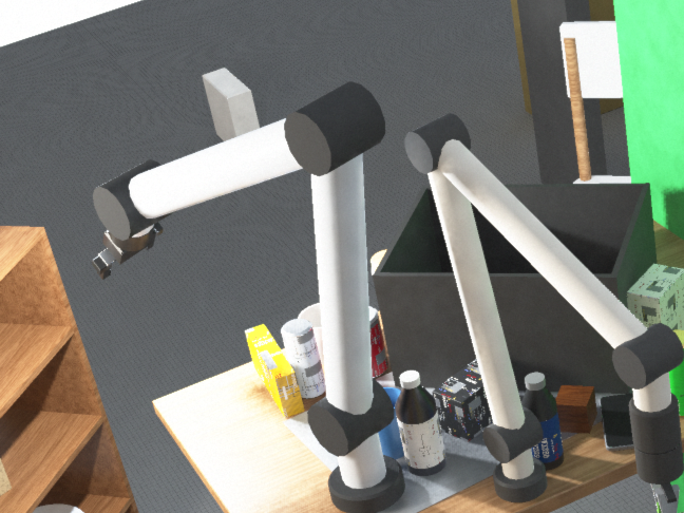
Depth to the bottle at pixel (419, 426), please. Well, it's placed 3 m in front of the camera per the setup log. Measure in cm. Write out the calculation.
Depth = 300.0 cm, as given
Answer: 300.0 cm
